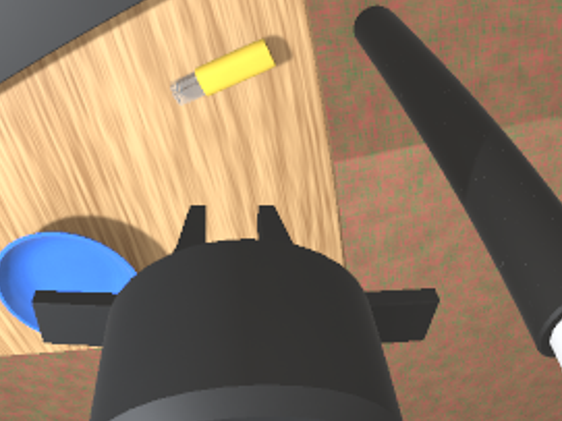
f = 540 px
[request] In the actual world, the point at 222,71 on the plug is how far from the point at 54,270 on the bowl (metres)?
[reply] 0.181
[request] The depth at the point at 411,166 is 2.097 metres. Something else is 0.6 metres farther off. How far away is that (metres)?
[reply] 2.697
